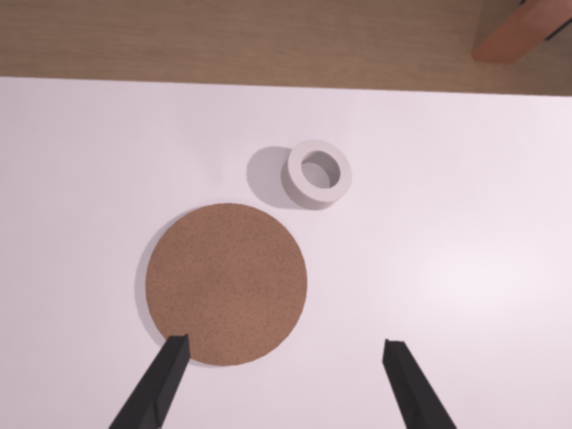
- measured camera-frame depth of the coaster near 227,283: 0.196 m
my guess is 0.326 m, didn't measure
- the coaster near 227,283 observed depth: 0.196 m
